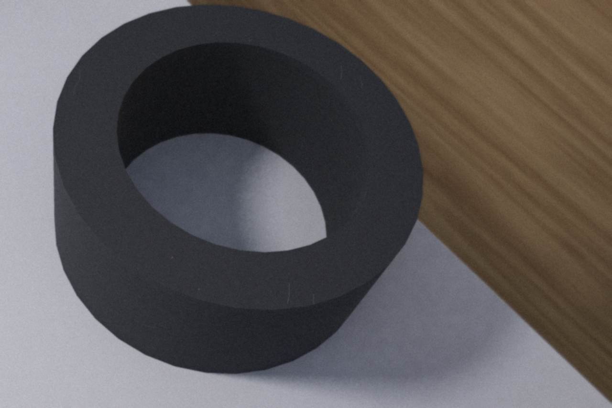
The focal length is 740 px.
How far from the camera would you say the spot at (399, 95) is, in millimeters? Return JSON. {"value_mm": 711}
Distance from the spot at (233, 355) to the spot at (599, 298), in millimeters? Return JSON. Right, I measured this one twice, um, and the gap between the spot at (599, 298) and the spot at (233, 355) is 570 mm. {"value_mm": 570}
